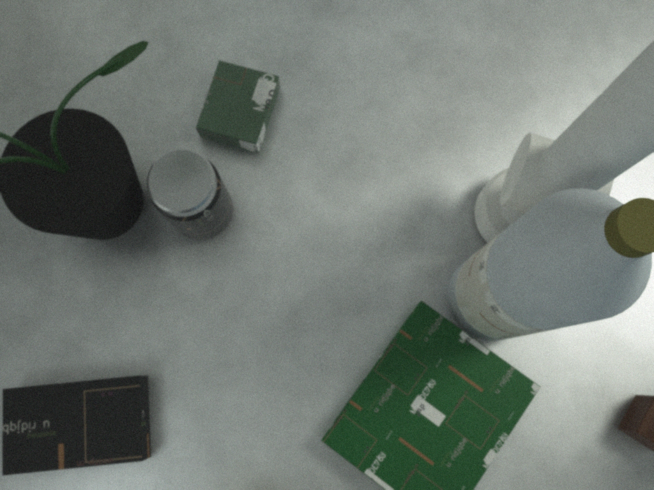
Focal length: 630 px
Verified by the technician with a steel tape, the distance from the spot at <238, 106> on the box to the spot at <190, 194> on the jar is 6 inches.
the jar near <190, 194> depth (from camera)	23 inches.
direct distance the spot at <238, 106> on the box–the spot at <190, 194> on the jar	6 inches.
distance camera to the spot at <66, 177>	23 inches.
